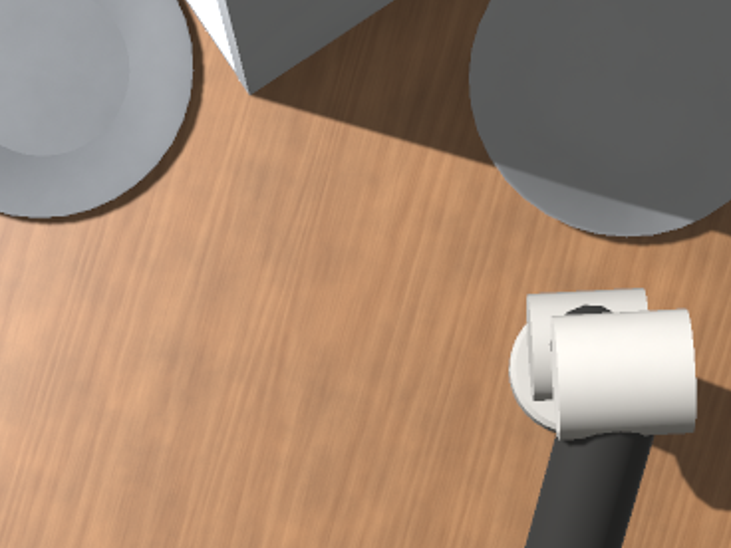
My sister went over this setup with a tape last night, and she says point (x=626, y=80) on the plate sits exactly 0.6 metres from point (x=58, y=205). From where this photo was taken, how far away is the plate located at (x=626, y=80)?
About 3.55 metres.

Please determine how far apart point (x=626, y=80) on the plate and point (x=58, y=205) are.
0.6 metres.

